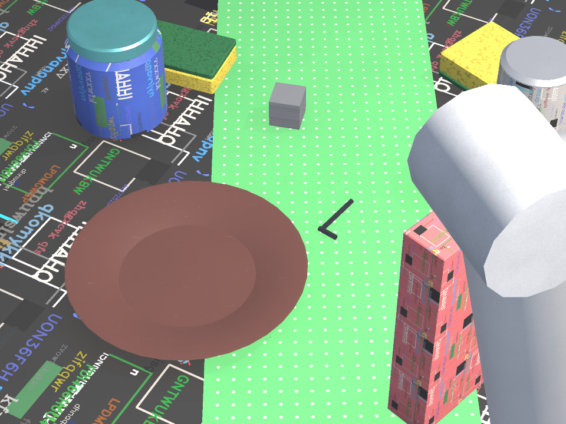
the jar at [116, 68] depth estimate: 114.8 cm
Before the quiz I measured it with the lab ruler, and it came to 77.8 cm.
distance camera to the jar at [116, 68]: 77.8 cm
